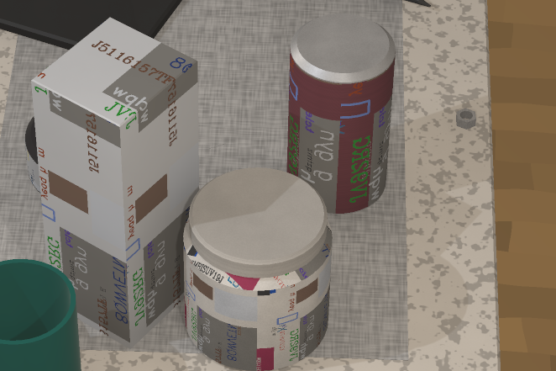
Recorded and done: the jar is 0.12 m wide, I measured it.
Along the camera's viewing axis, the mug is 1.72 m out.
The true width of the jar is 0.12 m.
